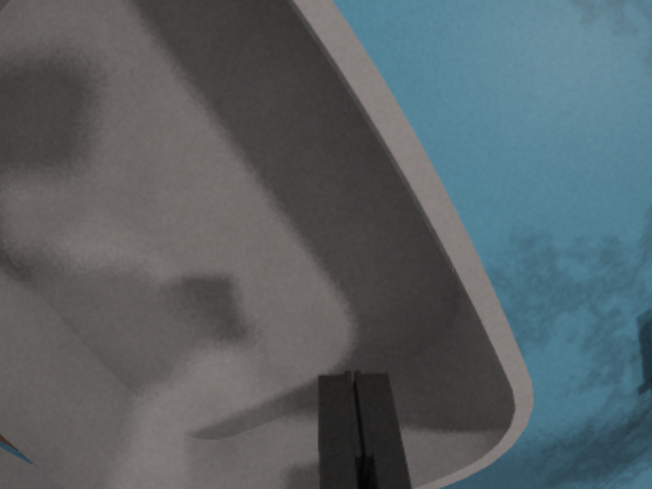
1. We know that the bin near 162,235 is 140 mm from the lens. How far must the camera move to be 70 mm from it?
70 mm
